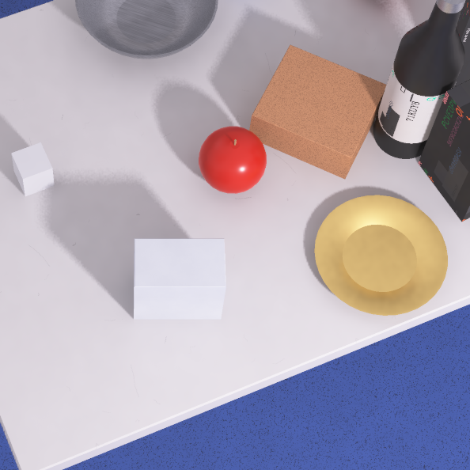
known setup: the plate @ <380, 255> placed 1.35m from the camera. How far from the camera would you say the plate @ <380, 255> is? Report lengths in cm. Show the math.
Depth ≈ 135.0 cm, as given
No estimate is needed, so the answer is 135.0 cm.
